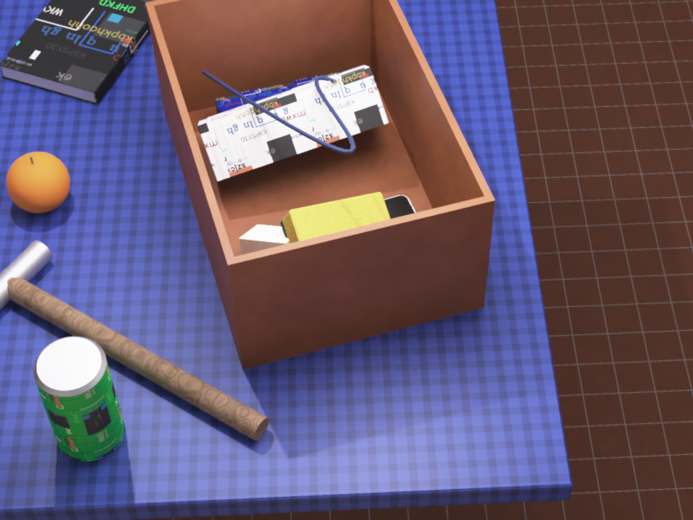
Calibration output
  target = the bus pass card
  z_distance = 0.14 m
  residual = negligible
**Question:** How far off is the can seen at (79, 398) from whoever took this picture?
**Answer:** 1.21 m

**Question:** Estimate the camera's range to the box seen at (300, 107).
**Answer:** 1.45 m

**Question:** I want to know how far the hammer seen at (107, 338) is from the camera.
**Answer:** 1.36 m

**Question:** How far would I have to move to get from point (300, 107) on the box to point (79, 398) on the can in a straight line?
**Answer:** 0.42 m

